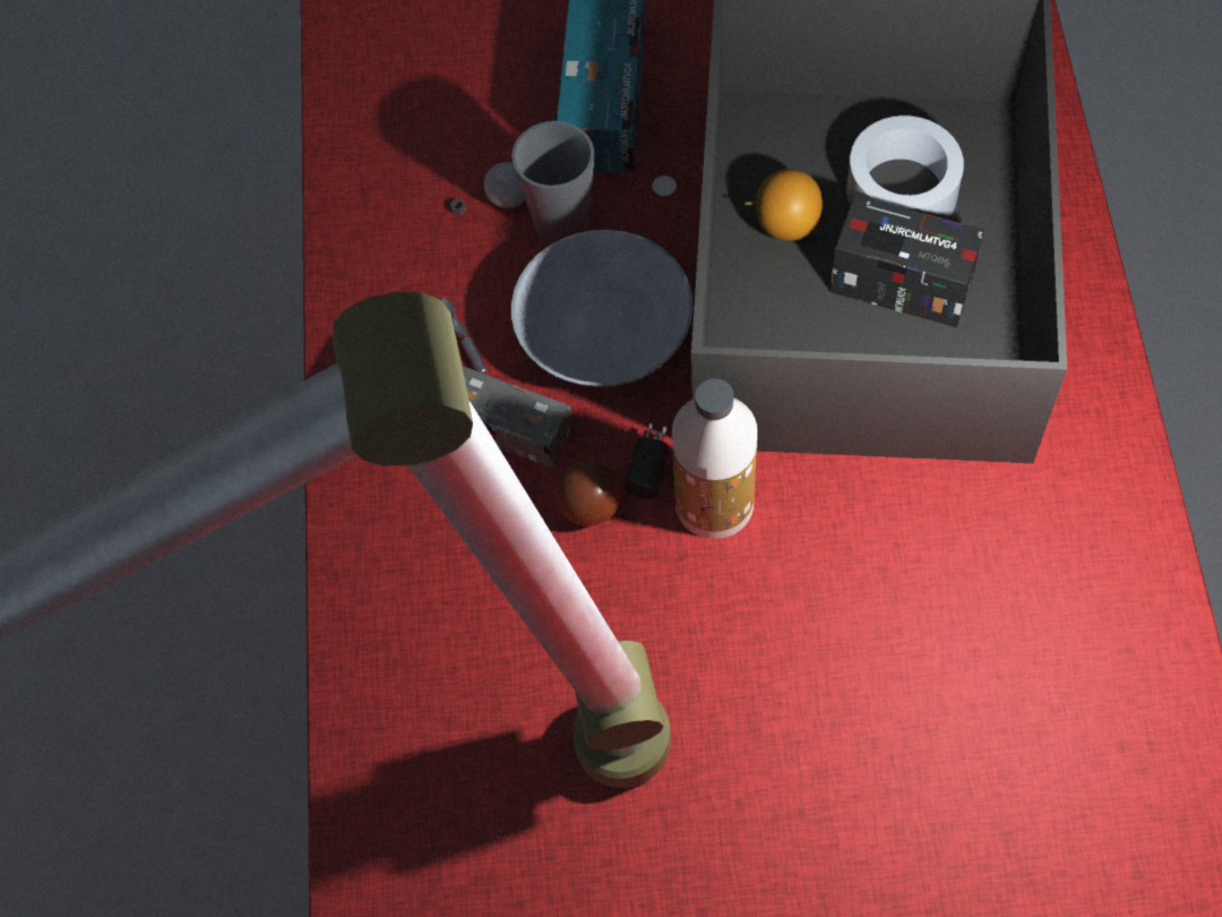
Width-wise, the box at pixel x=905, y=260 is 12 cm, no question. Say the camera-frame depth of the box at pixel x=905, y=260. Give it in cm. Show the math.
Physical size ≈ 12.0 cm (your figure)
Opposite edges: (838, 242), (971, 278)
Size in pixels = √((971 − 838)² + (278 − 242)²) = 138 px
Focal length ≈ 1790 px
Depth = focal length × physical size ÷ size in pixels = 1790 × 12.0 ÷ 138 = 155.7 cm
